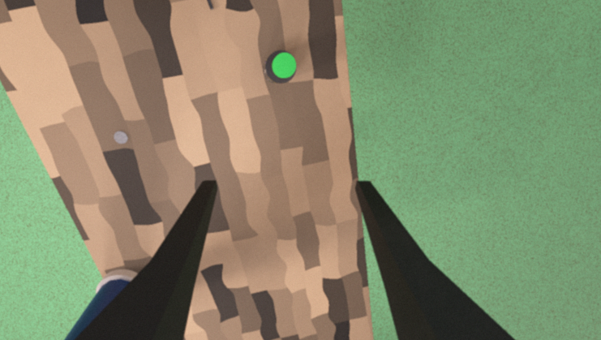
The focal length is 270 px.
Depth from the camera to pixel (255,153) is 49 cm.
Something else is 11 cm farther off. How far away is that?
60 cm.

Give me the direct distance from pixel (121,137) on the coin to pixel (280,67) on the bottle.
Approx. 30.1 cm.

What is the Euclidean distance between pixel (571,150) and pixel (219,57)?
Approx. 232.4 cm.

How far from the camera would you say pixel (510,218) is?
Approx. 191.8 cm.

